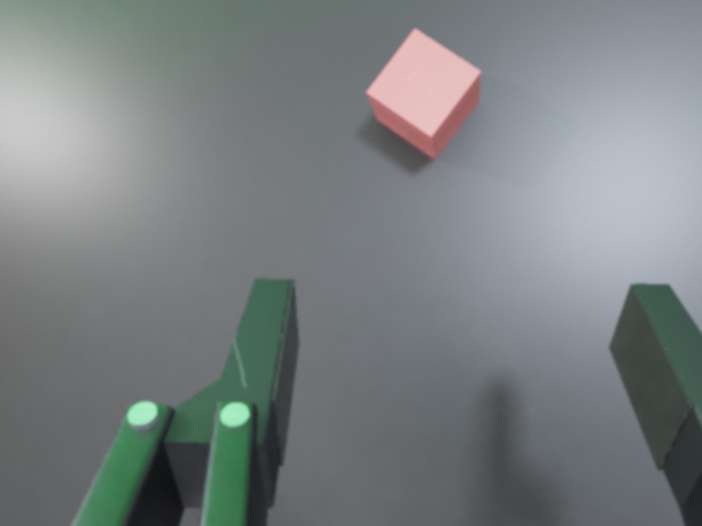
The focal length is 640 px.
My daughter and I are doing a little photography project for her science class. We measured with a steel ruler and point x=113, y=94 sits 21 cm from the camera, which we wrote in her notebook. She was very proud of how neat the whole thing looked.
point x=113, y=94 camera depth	21 cm
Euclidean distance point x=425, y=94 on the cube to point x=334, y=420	9.5 cm
